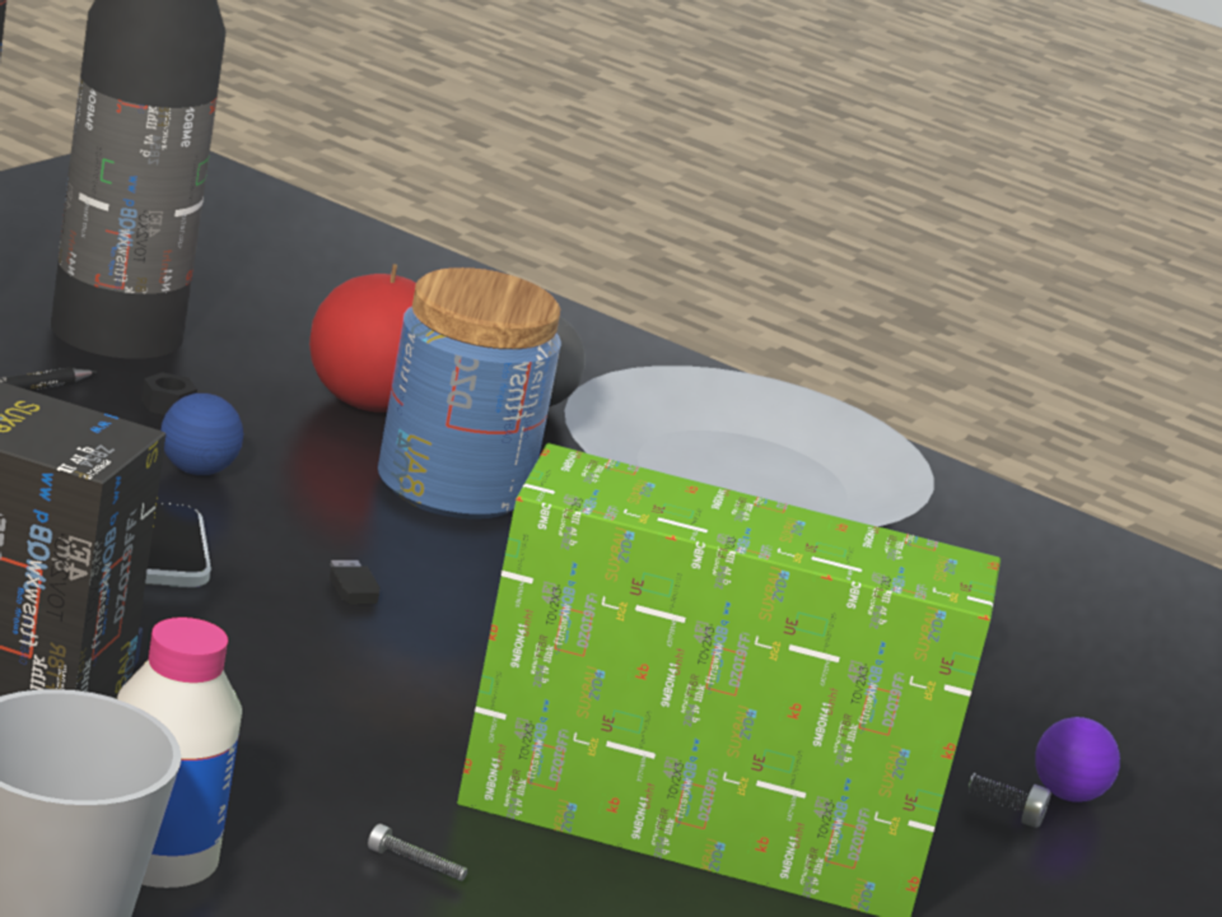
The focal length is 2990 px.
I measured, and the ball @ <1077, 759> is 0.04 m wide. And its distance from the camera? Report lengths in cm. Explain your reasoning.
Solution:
Physical span ~ 4.0 cm (your figure)
Edges: (1040, 778), (1114, 741)
Span in the image = sqrt((1114 - 1040)**2 + (778 - 741)**2) = 83 px
Depth = focal length * physical span / span in the image = 2990 * 4.0 / 83 = 144.1 cm
